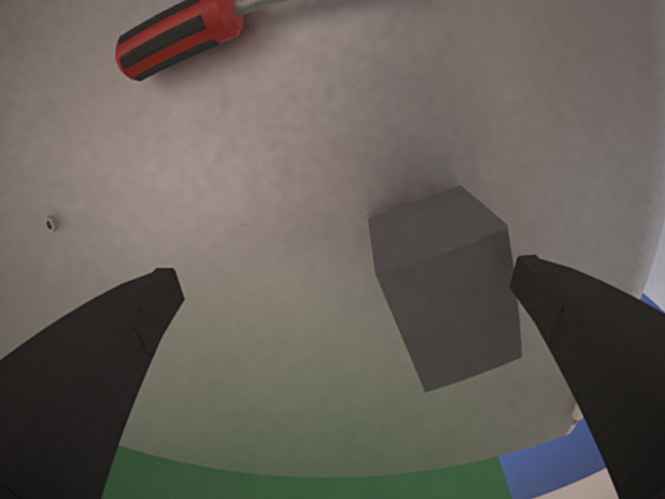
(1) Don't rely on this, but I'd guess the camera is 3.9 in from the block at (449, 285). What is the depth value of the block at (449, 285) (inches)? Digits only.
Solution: 3.8
